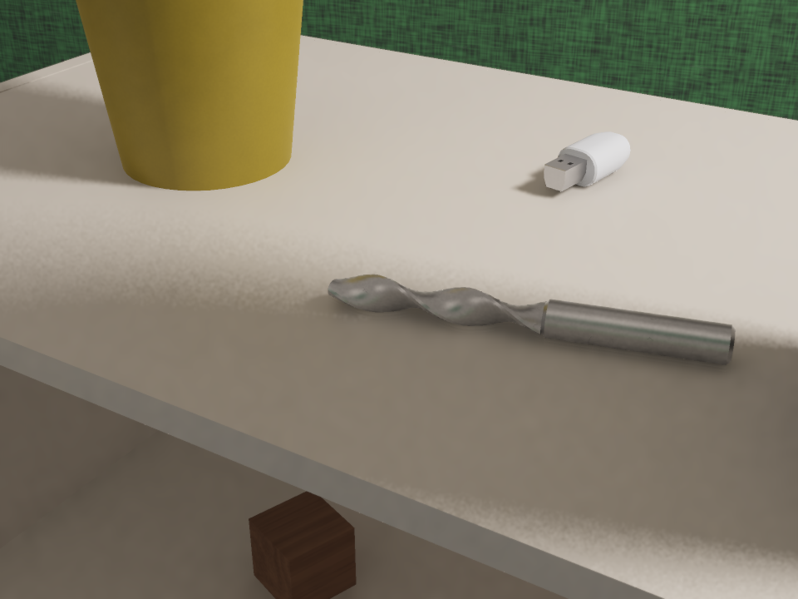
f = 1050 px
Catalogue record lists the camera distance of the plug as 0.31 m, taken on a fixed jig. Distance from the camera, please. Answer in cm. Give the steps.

Distance from the camera = 31.0 cm, as given
There's nothing to calculate: the depth is 31.0 cm.
